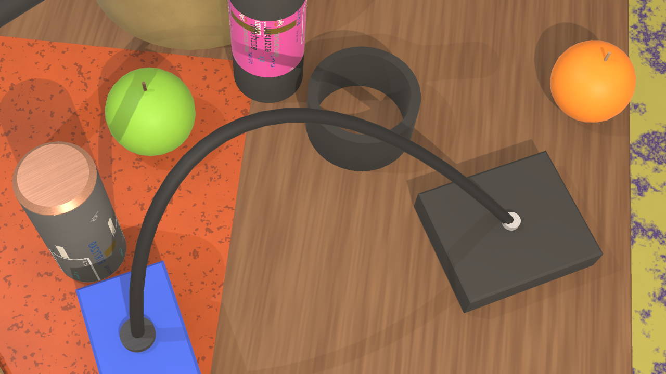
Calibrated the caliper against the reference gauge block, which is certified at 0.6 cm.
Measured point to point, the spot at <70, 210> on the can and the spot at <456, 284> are 29.1 cm apart.
